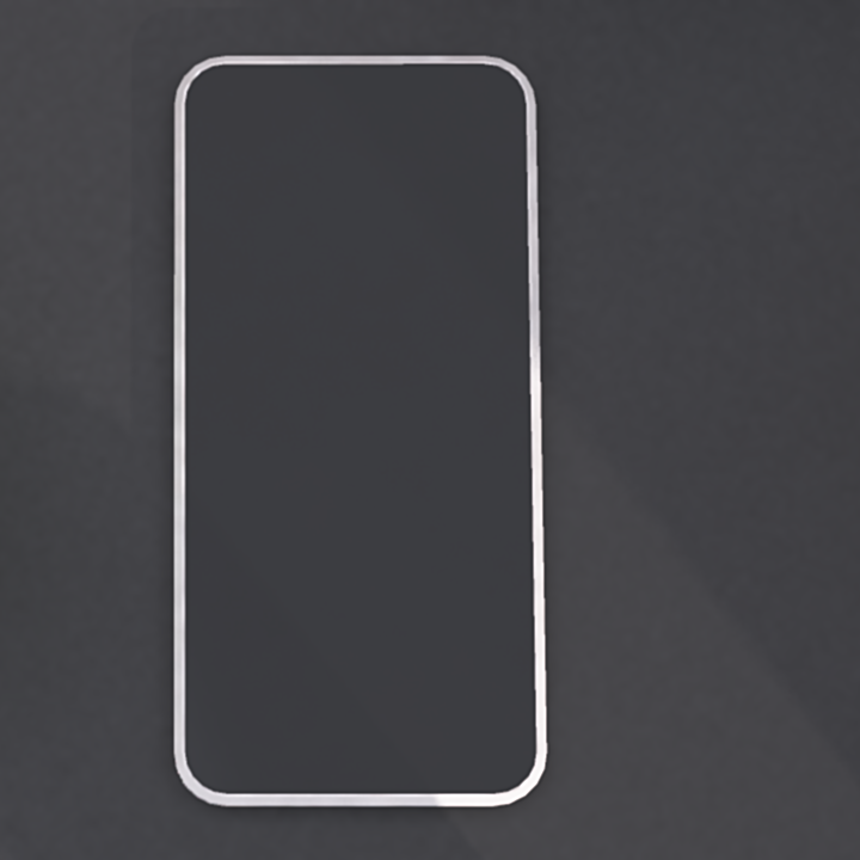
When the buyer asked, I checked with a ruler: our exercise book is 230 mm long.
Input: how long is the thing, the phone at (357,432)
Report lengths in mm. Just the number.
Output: 151
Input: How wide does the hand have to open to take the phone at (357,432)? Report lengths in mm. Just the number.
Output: 73
